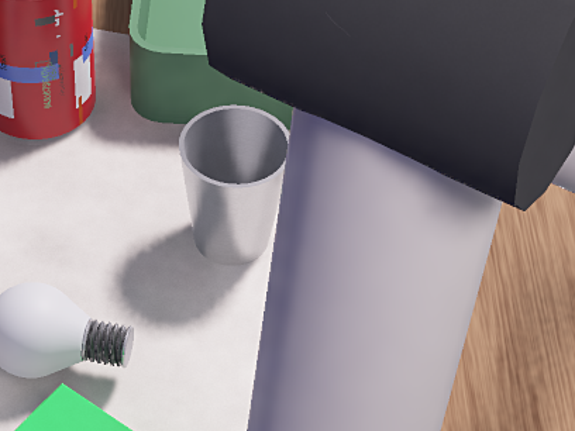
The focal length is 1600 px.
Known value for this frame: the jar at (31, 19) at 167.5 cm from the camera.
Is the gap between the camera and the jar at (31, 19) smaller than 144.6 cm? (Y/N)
N
